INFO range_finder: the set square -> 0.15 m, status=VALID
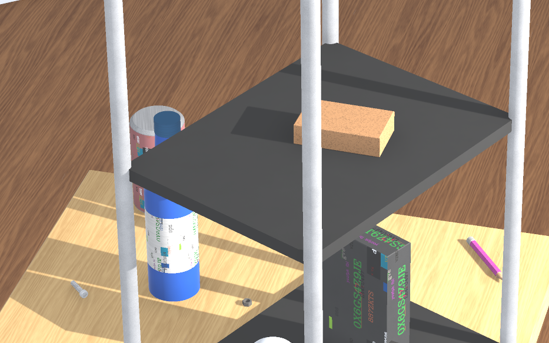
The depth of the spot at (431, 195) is 4.75 m.
